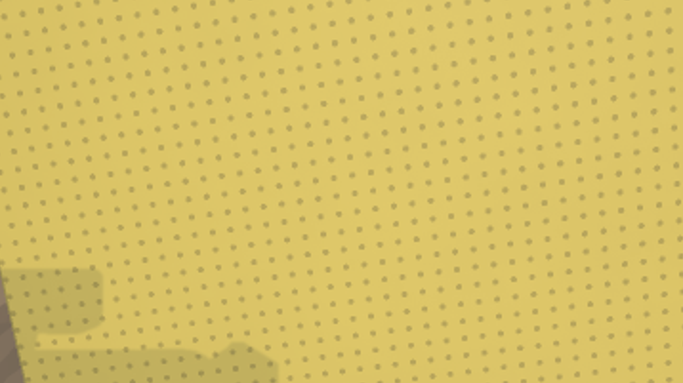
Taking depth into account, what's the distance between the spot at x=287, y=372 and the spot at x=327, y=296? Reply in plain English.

Straight-line distance, the spot at x=287, y=372 to the spot at x=327, y=296: 43 mm.

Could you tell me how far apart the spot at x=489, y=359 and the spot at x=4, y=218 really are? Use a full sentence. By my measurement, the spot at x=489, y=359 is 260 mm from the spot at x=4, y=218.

Measured point to point, the spot at x=489, y=359 and the spot at x=4, y=218 are 260 mm apart.

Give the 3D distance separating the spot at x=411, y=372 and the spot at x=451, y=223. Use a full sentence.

The distance from the spot at x=411, y=372 to the spot at x=451, y=223 is 81 mm.

